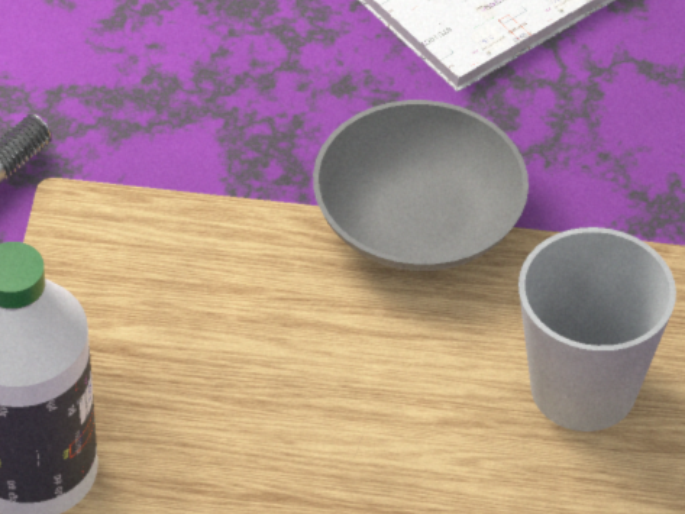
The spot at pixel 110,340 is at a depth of 1.58 m.
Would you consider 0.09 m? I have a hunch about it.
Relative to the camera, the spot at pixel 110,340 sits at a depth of 1.58 m.
